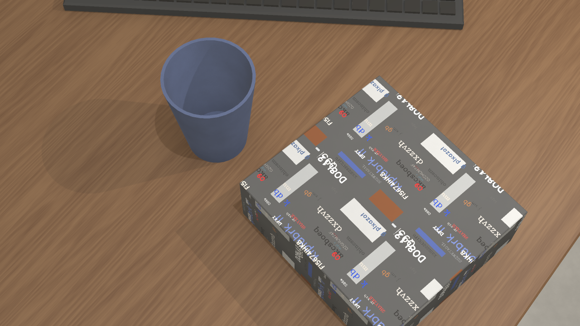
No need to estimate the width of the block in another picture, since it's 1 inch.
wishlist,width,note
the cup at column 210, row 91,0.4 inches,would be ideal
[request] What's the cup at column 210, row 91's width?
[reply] 3.2 inches.
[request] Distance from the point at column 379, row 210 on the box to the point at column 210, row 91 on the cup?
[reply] 8.6 inches.
